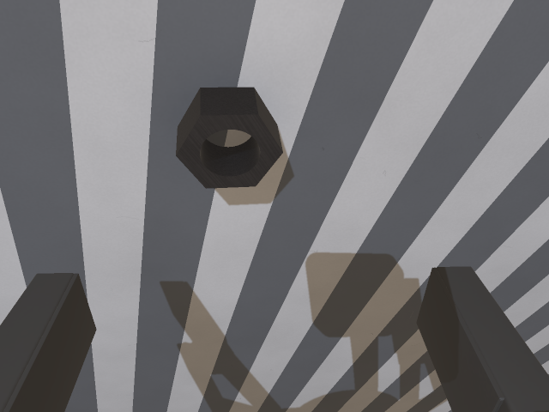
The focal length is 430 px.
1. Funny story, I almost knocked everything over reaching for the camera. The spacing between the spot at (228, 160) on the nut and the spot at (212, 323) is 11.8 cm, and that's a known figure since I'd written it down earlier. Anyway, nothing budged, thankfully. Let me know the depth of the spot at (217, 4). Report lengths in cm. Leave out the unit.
10.9
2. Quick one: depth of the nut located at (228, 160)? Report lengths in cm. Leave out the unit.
13.7
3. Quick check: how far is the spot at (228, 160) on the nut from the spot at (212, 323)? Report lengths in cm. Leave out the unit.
11.8
